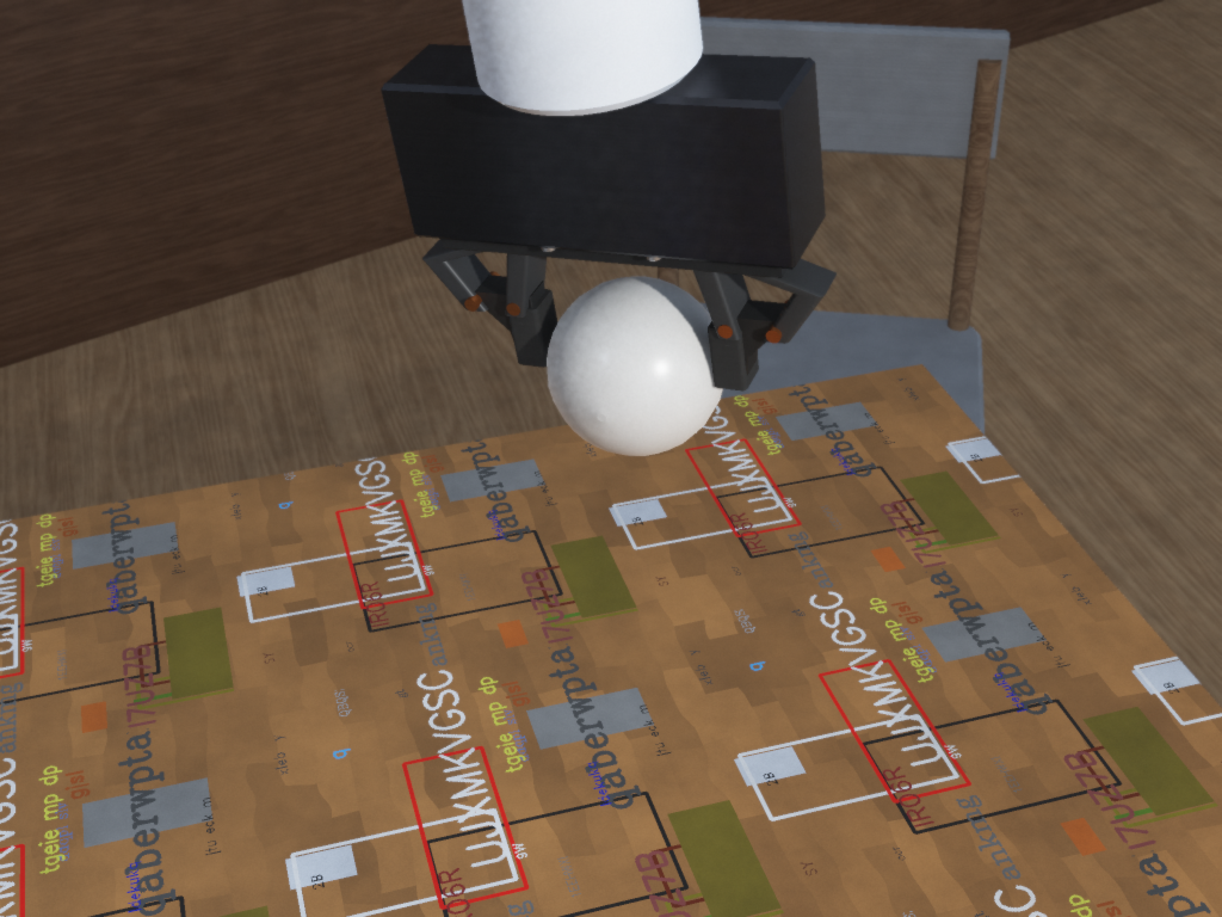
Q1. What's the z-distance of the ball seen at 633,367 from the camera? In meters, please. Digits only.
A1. 0.498

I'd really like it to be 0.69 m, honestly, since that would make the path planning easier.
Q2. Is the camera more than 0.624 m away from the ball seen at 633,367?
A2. No.

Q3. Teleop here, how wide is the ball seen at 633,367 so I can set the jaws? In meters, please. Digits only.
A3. 0.051

